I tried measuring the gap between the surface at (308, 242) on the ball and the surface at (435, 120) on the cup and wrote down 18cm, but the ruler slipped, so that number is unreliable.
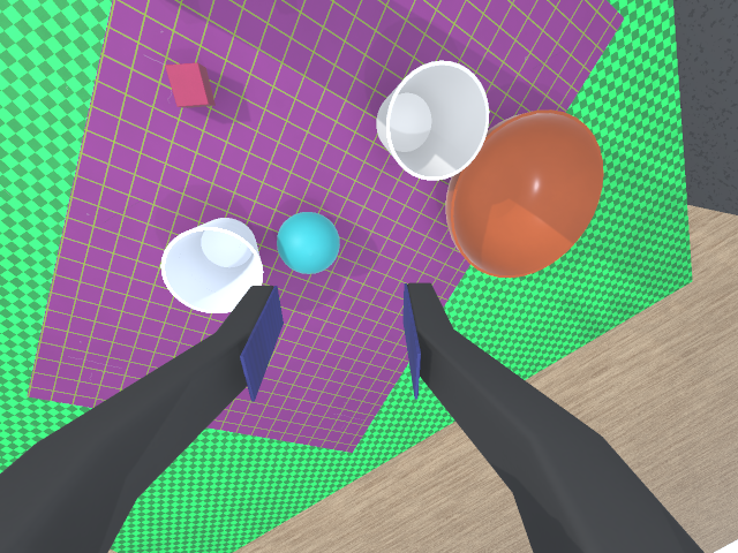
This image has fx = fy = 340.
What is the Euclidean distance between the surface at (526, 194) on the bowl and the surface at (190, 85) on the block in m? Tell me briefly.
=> 0.38 metres
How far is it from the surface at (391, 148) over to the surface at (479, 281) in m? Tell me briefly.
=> Roughly 0.262 metres in a straight line.
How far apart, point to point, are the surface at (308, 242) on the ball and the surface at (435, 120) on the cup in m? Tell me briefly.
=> About 0.188 metres.
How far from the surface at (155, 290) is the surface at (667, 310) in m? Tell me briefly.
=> I'd say 1.933 metres.
